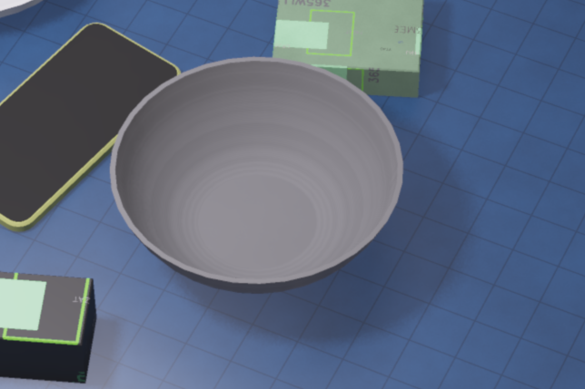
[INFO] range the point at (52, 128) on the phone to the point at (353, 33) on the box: 0.19m.
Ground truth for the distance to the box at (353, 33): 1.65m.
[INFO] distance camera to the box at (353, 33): 1.65m.
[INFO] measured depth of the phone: 1.63m.
